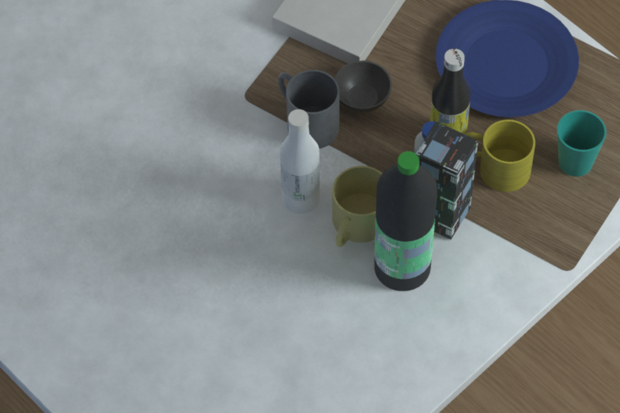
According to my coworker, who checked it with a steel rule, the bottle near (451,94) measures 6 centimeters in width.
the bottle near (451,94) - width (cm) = 6
